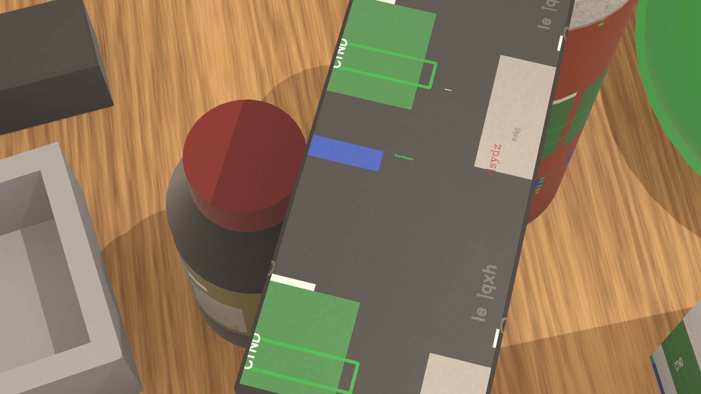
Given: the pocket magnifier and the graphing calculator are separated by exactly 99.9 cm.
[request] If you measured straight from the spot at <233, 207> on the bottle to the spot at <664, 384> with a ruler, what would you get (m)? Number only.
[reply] 0.151
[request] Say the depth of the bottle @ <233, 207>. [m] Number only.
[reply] 0.29
